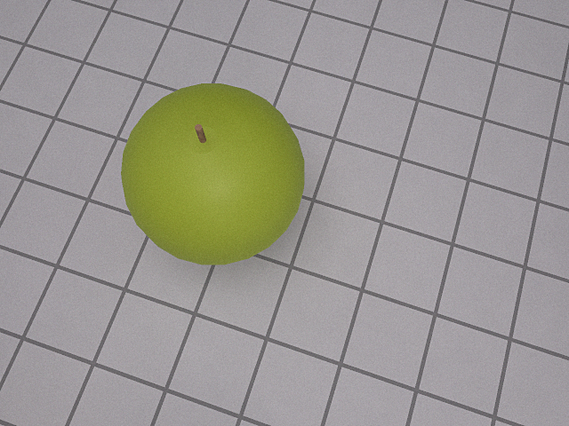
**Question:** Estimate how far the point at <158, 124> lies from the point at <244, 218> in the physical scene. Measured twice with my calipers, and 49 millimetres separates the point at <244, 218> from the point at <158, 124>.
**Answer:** 49 millimetres

